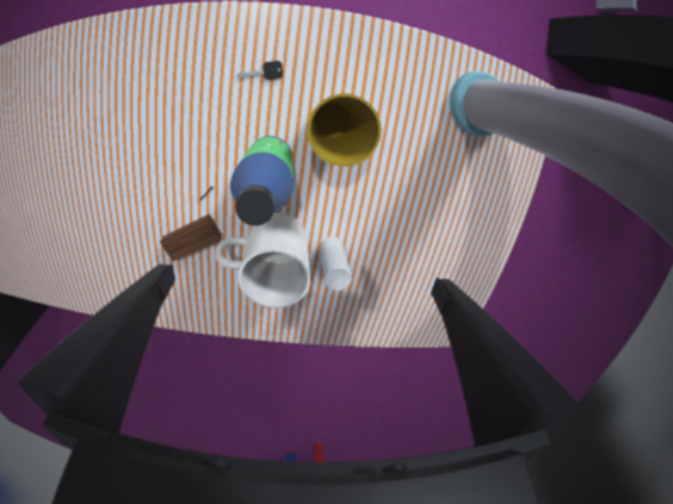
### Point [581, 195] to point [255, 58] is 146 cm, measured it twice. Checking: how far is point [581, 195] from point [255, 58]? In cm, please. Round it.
146 cm

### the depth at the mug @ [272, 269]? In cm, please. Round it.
approx. 32 cm

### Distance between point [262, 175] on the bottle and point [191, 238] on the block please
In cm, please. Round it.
approx. 15 cm

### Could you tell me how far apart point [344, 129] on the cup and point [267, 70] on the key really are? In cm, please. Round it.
approx. 9 cm

